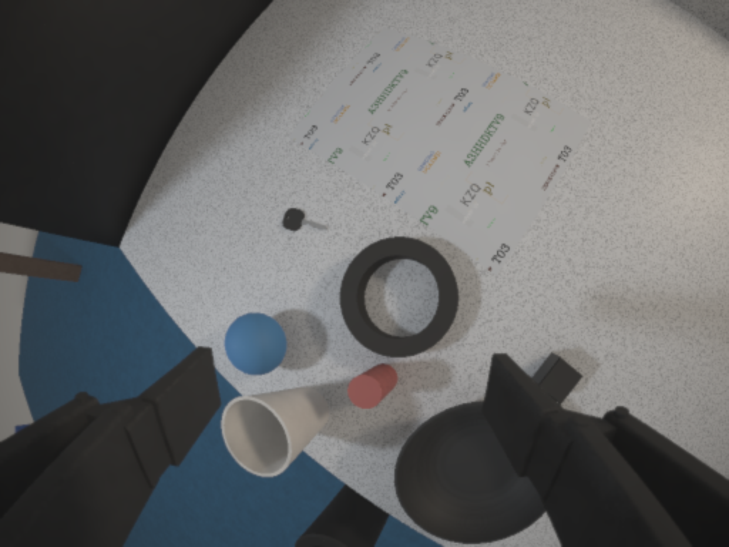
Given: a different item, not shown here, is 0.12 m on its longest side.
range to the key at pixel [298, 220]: 0.35 m
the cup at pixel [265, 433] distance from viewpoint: 0.29 m
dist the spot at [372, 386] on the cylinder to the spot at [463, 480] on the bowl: 0.15 m
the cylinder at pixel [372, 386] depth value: 0.25 m
